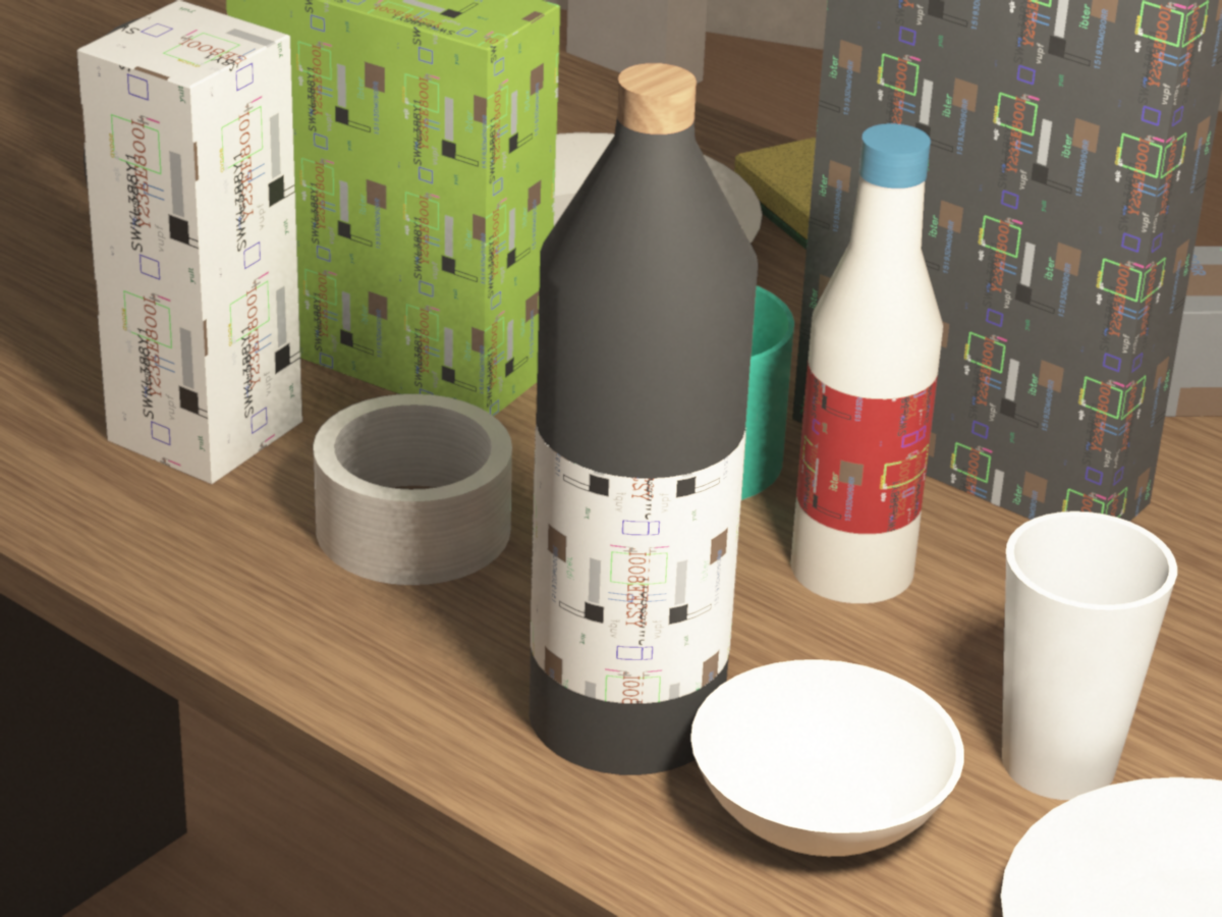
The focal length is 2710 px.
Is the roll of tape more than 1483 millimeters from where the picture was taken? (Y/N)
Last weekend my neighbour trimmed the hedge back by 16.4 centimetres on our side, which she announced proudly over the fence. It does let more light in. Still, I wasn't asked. N.
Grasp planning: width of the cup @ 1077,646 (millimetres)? About 61 millimeters.
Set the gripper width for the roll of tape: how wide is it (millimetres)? About 93 millimeters.
